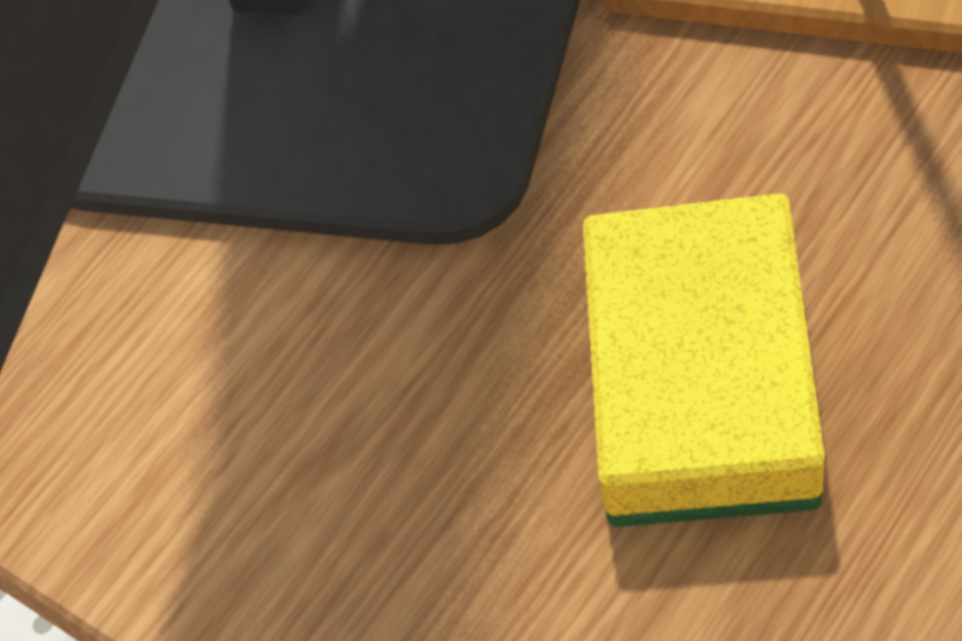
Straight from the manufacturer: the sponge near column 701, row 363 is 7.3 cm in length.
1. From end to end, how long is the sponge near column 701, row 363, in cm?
7.3
